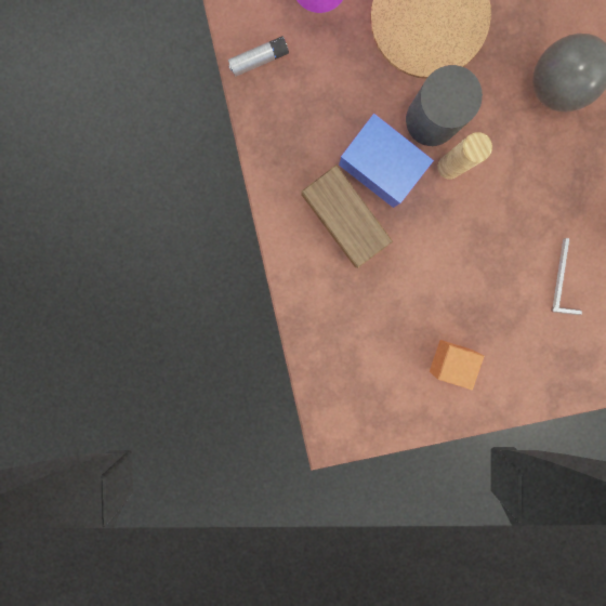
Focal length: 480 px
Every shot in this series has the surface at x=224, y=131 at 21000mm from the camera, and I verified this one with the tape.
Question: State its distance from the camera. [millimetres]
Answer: Roughly 1296mm. The 21000mm figure must have the wrong number or unit.

